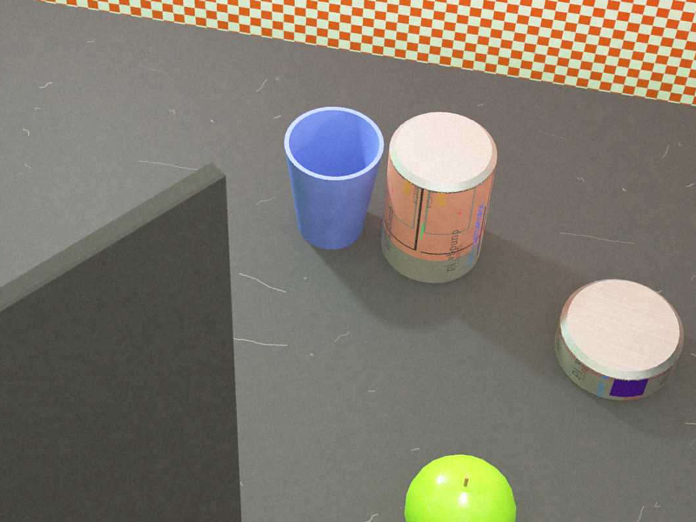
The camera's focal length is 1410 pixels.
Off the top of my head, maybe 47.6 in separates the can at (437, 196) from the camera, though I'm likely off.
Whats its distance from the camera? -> Along the camera's viewing axis, the can at (437, 196) is 37.5 in out.
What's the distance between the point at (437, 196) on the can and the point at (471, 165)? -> The straight-line distance between the point at (437, 196) on the can and the point at (471, 165) is 1.3 in.
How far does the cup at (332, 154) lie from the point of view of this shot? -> Seen from the camera, the cup at (332, 154) lies at a depth of 41 in.
